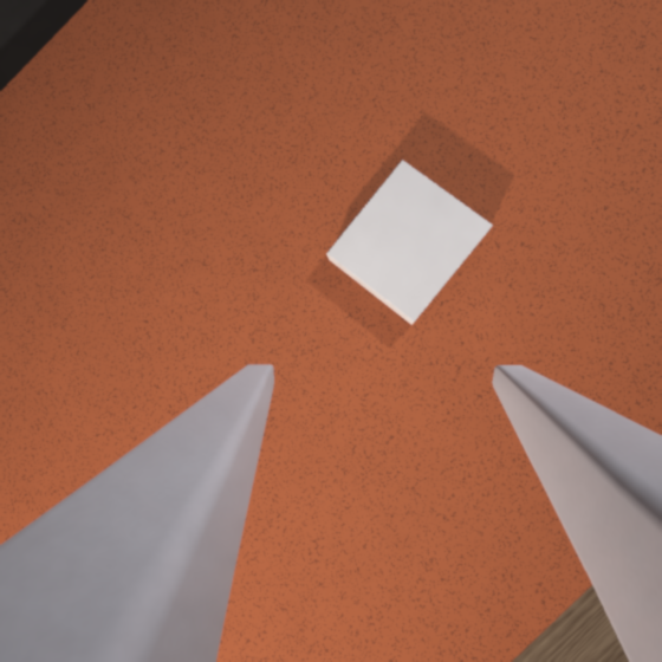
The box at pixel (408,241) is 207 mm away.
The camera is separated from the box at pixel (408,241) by 207 mm.
